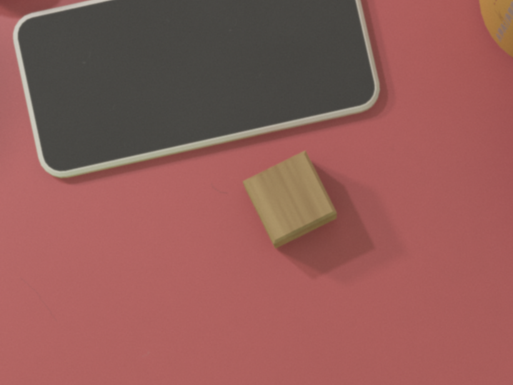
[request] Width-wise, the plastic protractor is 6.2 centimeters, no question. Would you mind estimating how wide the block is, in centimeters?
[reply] approx. 3 centimetres
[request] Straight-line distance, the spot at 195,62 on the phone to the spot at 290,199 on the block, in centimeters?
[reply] approx. 7.7 centimetres
